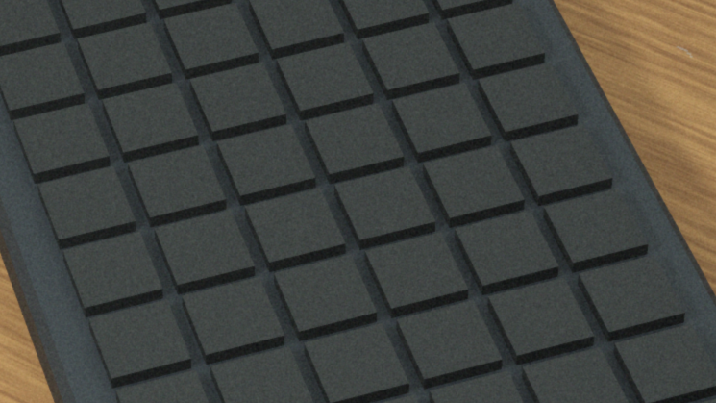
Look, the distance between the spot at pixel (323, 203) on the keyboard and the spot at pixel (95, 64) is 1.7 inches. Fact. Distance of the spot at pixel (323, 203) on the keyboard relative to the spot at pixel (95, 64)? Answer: 1.7 inches
